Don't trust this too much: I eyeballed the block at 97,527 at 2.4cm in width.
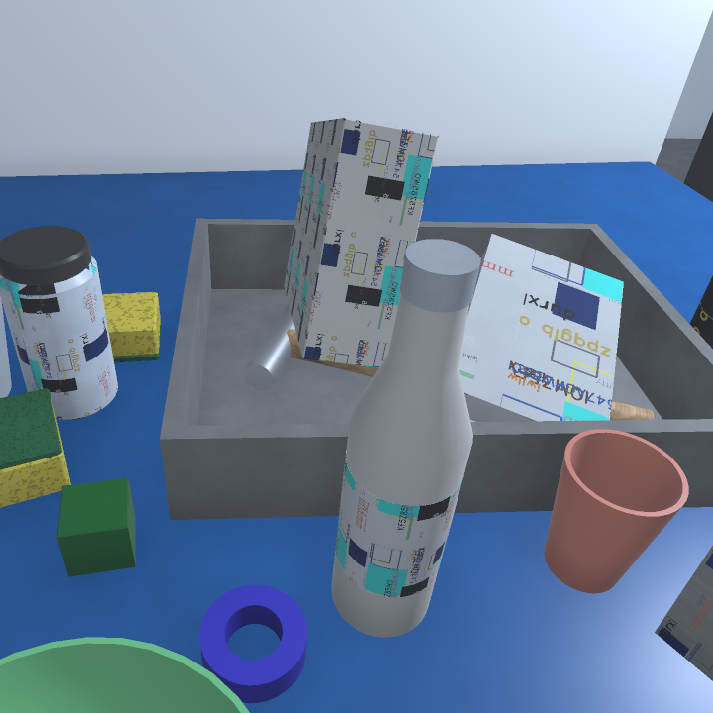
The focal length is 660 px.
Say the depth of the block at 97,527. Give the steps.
Physical size ≈ 4.3 cm
Edges: (58, 532), (134, 522)
Size in the image = √((134 - 58)² + (532 - 522)²) = 77 px
Depth = focal length · physical size / size in the image = 660 · 4.3 / 77 = 36.9 cm
